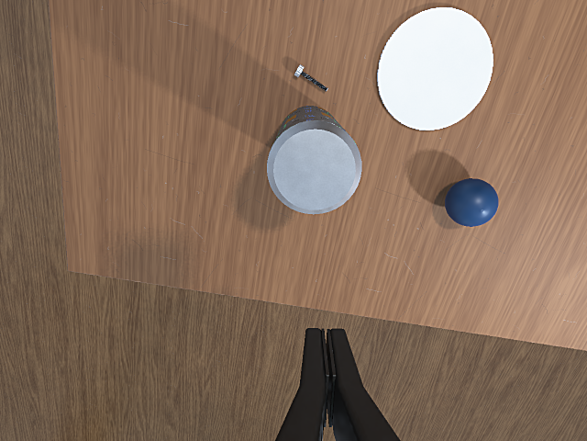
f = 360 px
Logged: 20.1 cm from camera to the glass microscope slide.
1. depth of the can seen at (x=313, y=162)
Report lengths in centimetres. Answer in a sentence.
Relative to the camera, the can seen at (x=313, y=162) sits at a depth of 19.4 cm.
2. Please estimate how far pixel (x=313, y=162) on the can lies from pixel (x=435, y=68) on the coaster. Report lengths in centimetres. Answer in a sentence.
The vector from pixel (x=313, y=162) on the can to pixel (x=435, y=68) on the coaster has a length of 17.4 cm.
